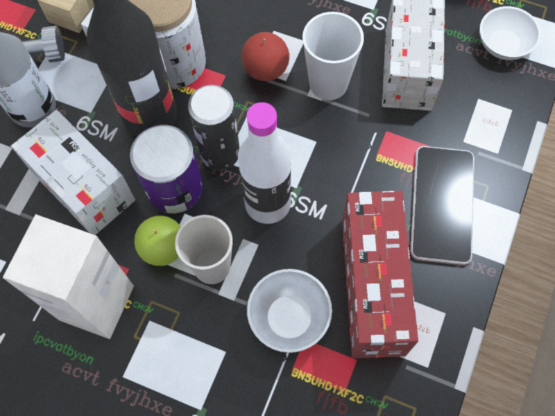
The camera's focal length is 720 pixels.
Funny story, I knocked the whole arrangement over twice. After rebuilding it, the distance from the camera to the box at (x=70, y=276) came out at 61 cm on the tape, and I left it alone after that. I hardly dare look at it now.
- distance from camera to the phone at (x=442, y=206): 80 cm
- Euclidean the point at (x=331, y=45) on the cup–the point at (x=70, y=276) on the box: 41 cm
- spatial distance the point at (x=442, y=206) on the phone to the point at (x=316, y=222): 14 cm
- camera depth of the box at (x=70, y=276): 61 cm
